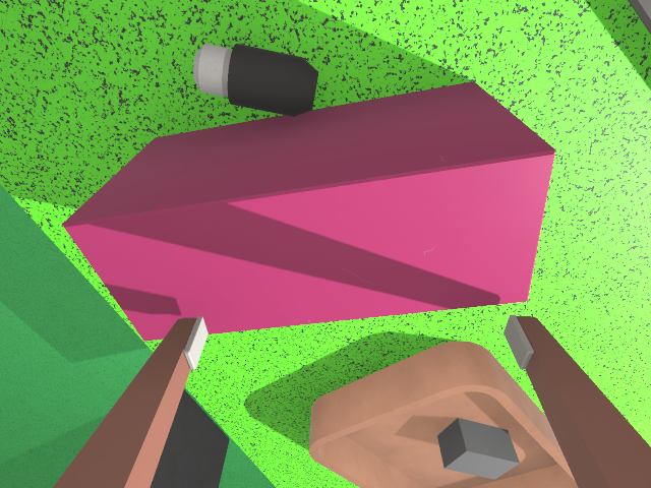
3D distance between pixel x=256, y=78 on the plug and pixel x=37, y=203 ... 147 millimetres
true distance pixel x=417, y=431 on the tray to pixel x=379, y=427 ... 33 millimetres
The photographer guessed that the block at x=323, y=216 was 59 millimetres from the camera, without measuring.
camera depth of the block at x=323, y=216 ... 111 millimetres
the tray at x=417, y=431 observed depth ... 321 millimetres
